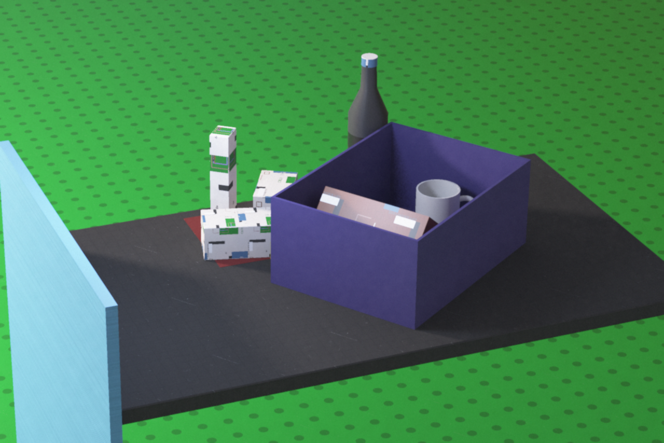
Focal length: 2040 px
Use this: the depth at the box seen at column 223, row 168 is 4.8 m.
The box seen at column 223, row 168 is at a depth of 4.8 m.
